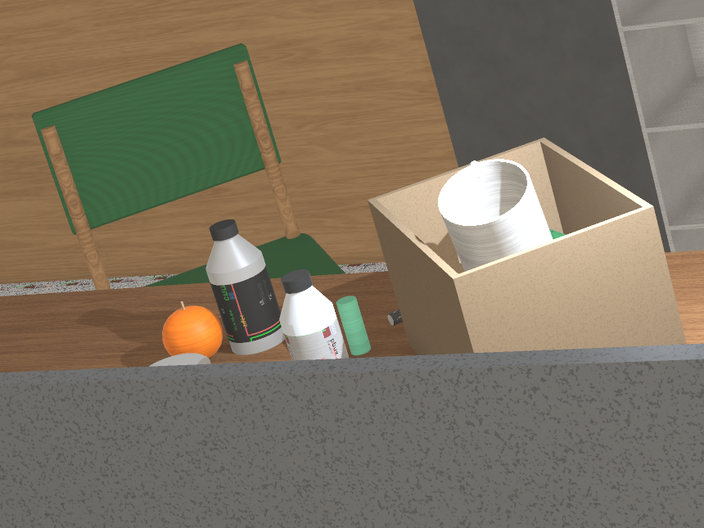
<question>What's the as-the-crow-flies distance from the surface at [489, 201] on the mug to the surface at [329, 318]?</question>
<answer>Approx. 0.21 m.</answer>
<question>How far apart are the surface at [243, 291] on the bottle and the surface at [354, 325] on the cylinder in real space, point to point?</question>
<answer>Approx. 0.15 m.</answer>
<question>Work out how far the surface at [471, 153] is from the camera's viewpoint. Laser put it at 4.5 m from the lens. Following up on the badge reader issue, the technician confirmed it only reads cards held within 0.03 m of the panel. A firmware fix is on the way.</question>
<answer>4.5 m.</answer>
